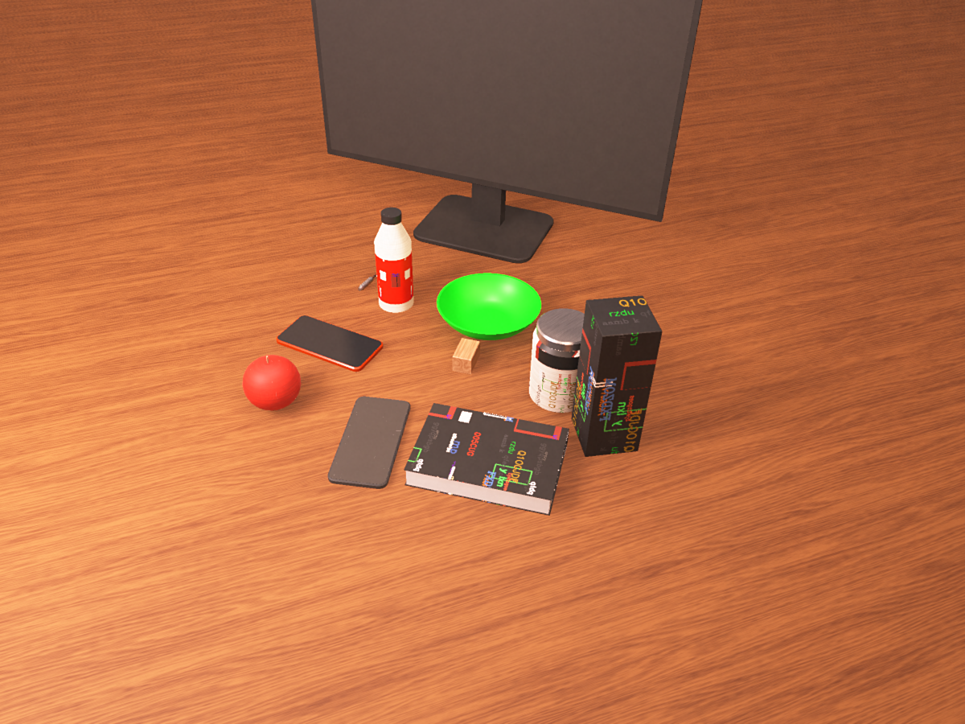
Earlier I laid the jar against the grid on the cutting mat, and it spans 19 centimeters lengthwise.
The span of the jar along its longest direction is 19 centimeters.
